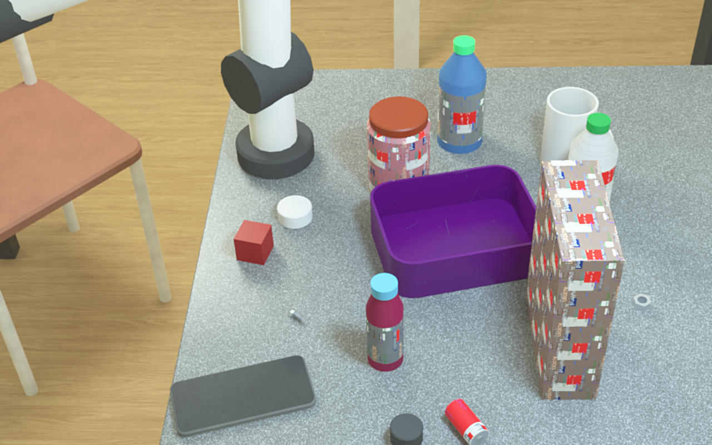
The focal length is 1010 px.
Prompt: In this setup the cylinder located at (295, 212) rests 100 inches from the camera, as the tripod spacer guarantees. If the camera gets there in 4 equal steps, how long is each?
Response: 25 inches.

